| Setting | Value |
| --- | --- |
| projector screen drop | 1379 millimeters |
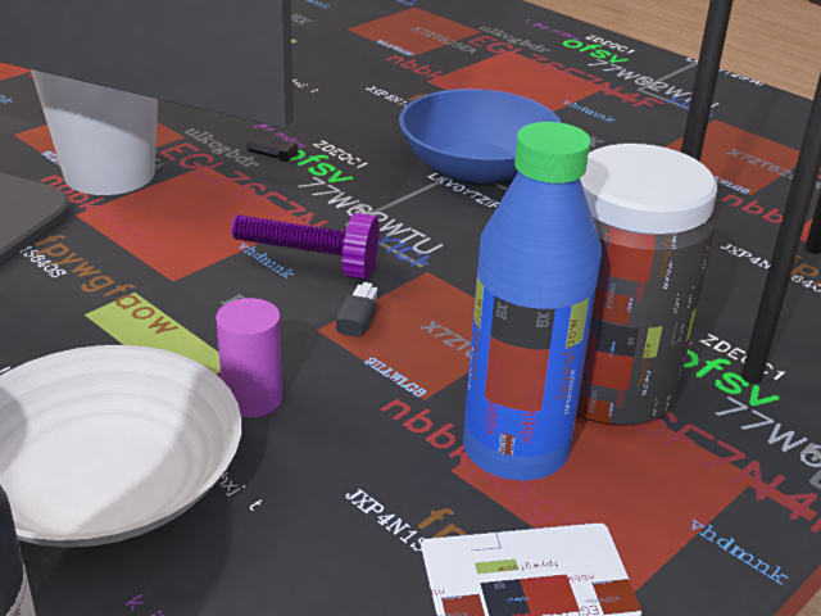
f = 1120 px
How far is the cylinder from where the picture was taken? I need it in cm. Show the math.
Real size ≈ 5.9 cm
Edge pixels: (247, 299), (251, 416)
Size in pixels = √((251 - 247)² + (416 - 299)²) = 117 px
Depth = focal length · real size / size in pixels = 1120 · 5.9 / 117 = 56.5 cm
